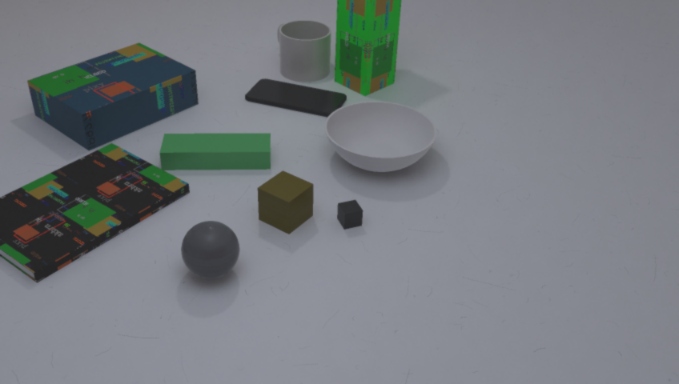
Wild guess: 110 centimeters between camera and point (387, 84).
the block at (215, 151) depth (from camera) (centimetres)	102.4
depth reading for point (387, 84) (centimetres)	126.7
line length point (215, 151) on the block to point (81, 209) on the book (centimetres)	19.8
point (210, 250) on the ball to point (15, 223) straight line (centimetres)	27.1
